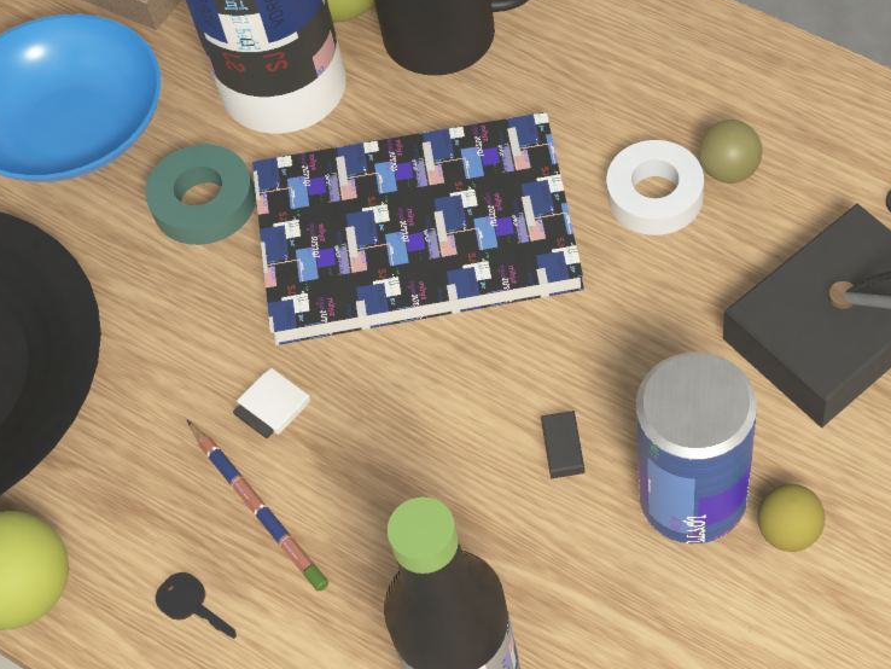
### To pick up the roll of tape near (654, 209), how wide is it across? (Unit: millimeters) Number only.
63

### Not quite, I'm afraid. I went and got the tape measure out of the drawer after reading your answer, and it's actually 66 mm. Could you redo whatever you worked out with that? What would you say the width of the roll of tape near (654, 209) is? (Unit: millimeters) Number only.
66

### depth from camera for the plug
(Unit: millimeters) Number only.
1079

